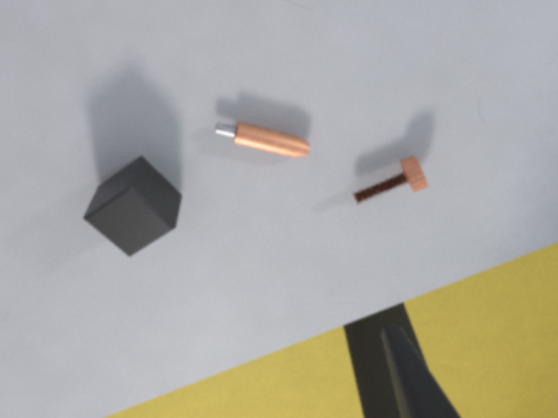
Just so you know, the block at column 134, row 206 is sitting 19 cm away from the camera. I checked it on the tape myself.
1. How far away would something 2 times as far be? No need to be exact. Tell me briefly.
That comes to 38 cm.
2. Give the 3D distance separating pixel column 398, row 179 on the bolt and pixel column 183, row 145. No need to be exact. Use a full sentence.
As the crow flies, pixel column 398, row 179 on the bolt to pixel column 183, row 145 is 10 cm.
